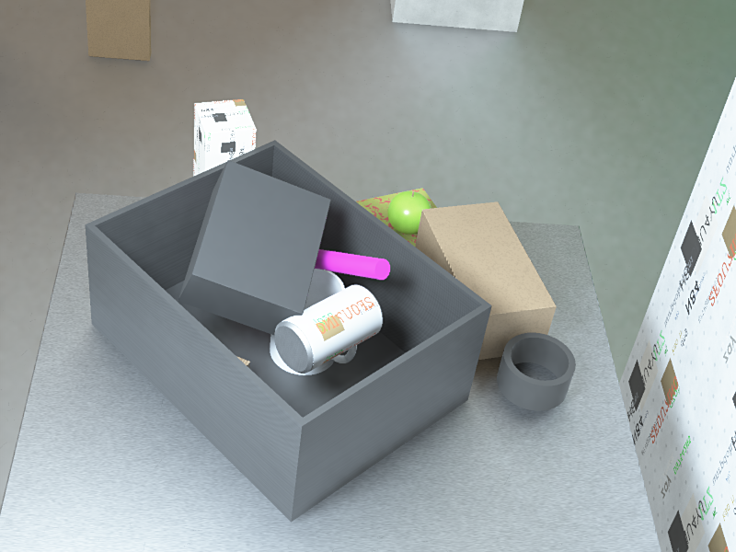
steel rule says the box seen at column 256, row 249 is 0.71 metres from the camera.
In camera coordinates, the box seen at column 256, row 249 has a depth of 0.71 metres.
